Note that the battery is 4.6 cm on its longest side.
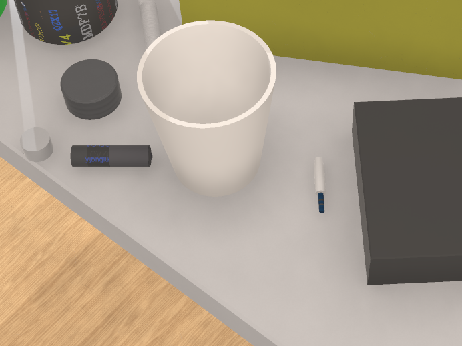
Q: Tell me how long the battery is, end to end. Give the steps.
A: Real size ≈ 4.6 cm (your figure)
So the length is 4.6 cm.
